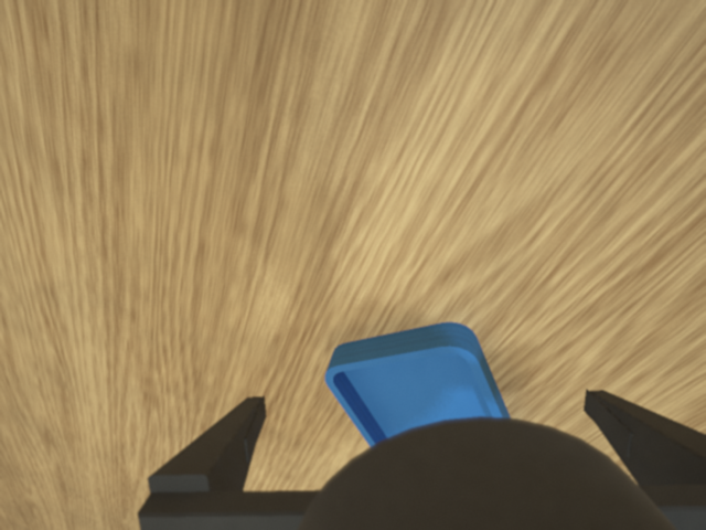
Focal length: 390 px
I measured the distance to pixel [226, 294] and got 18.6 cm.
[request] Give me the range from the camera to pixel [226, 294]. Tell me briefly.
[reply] That's given as 18.6 cm.
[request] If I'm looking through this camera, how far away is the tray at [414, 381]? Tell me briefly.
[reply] It's 18.7 cm away.
